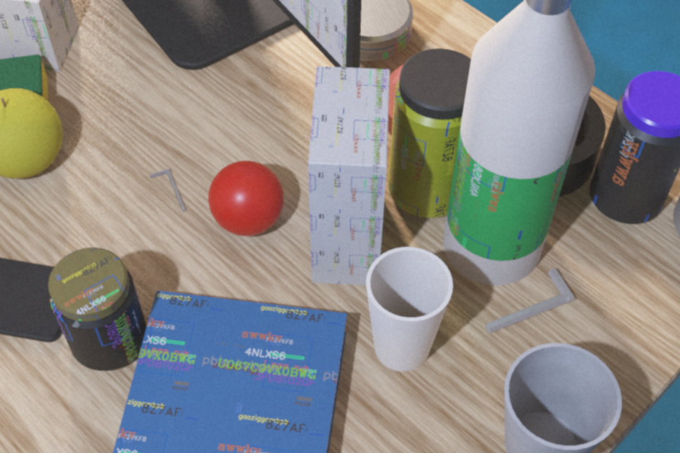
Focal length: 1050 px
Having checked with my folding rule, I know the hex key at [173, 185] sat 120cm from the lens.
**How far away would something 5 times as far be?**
600cm

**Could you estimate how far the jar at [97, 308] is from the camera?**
97.6cm

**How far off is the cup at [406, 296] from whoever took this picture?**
106.3cm

